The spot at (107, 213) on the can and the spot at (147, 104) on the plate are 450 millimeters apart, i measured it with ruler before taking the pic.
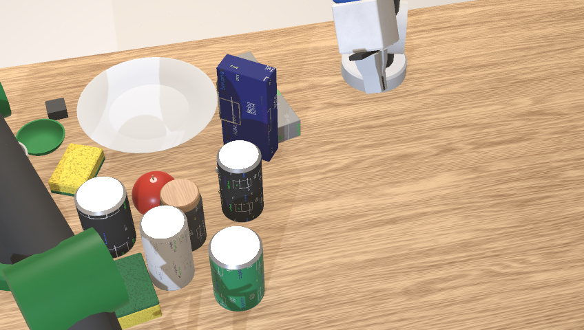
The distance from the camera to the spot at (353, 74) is 1956 millimeters.
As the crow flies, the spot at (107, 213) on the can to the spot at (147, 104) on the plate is 450 millimeters.
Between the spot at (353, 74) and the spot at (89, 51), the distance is 1816 millimeters.
